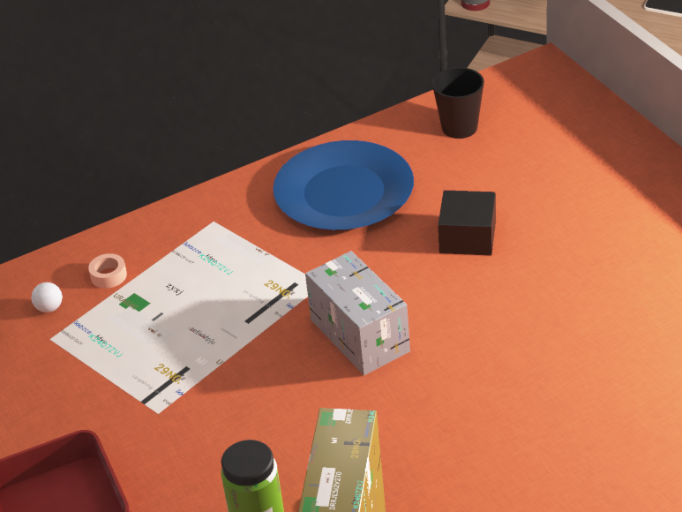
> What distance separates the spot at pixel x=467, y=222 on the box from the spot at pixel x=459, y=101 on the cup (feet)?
0.8ft.
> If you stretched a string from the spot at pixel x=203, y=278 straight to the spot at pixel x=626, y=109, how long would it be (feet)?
2.2ft.
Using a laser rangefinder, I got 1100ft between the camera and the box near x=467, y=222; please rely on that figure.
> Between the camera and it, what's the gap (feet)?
It looks closer to 7ft, so I'd double-check that 1100ft.
